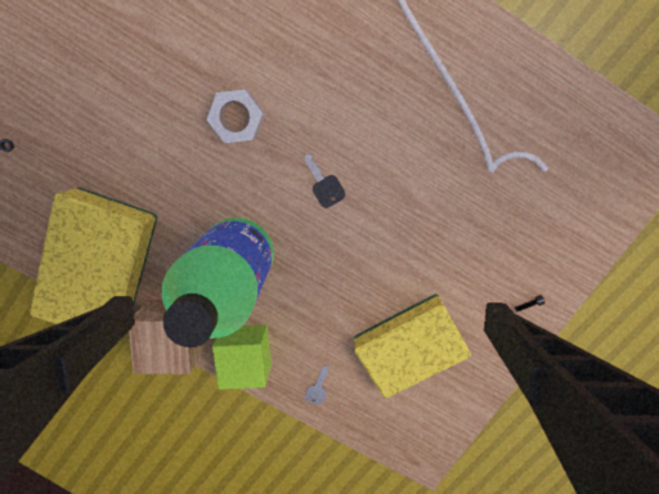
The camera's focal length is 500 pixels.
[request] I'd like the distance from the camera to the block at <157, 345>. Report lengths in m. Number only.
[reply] 0.417
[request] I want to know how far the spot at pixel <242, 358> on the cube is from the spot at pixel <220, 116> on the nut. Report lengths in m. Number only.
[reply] 0.201
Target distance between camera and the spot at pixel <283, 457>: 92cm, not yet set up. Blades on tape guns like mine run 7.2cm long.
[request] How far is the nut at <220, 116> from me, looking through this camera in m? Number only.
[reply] 0.399
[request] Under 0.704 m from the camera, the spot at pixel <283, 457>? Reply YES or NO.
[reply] YES
